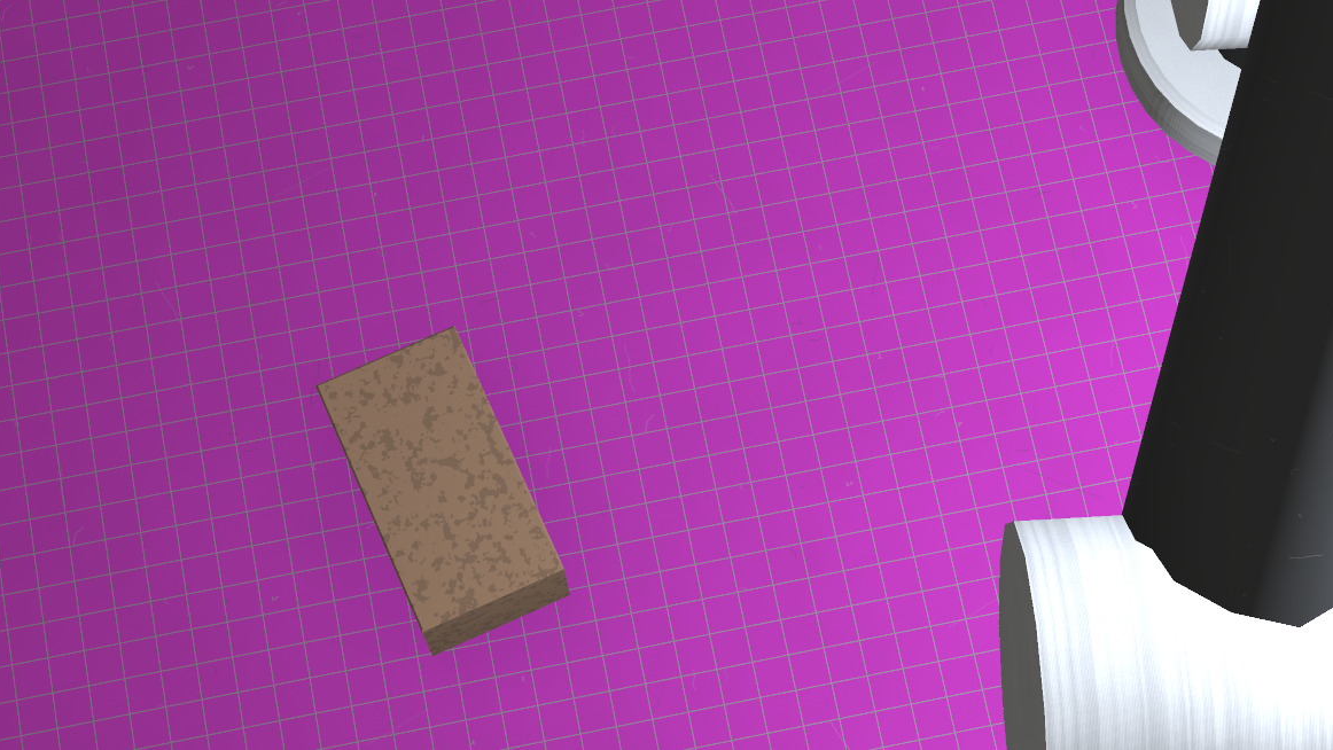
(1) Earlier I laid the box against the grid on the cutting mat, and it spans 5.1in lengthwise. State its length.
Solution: 5.1in
